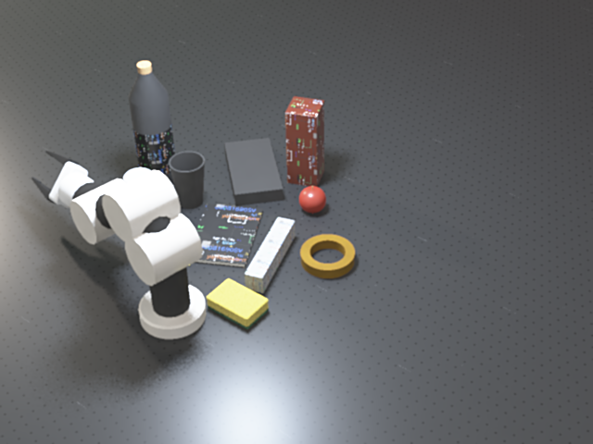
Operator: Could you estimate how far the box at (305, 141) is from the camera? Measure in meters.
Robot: Estimated at 2.22 m.
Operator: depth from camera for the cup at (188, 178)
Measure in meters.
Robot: Close to 2.17 m.
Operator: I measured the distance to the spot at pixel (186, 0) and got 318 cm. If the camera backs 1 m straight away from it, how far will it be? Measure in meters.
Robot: It works out to 4.18 m.
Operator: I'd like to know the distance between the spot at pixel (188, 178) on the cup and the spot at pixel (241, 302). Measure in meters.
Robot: It comes to 0.38 m.
